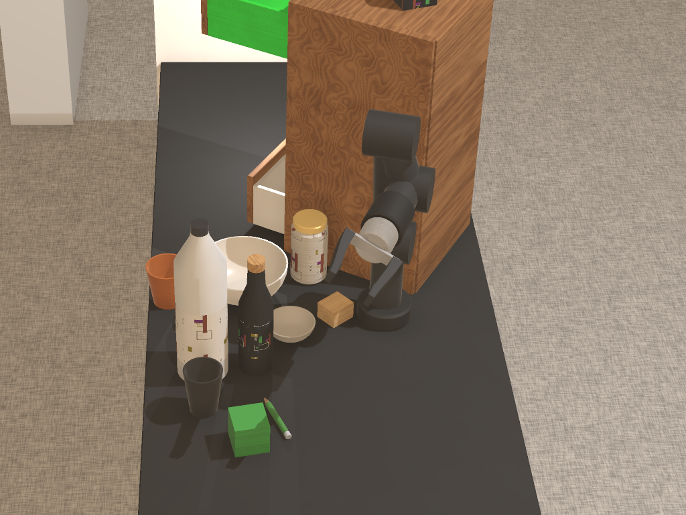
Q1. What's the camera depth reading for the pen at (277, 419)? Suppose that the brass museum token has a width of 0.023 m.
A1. 2.56 m

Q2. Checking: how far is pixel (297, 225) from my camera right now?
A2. 2.79 m

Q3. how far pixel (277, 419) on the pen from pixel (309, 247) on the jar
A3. 0.38 m

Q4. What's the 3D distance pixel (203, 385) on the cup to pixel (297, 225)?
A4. 0.41 m

